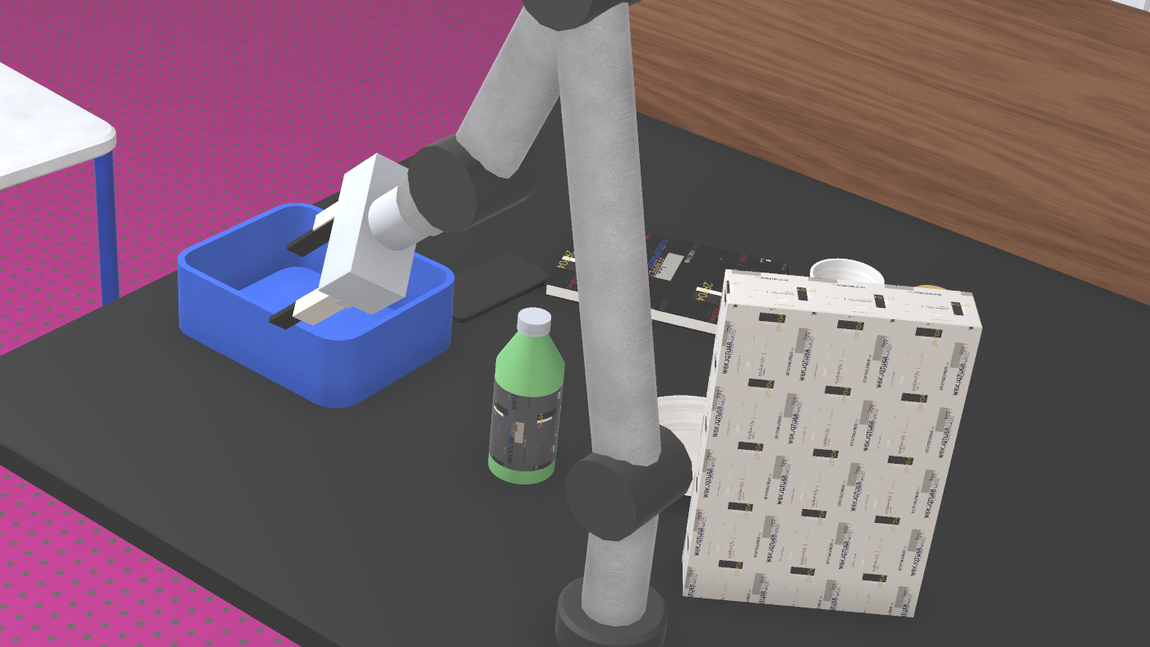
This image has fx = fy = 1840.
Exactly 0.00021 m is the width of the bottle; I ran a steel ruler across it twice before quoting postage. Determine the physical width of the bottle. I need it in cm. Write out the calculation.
0.00021 m can't be right, so I'll go by the picture.
Depth ≈ 167.5 cm
Opposite edges: (493, 392), (561, 399)
Apparent span = √((561 - 493)² + (399 - 392)²) = 68 px
Physical span = depth · apparent span / focal length = 167.5 · 68 / 1840 = 6.2 cm
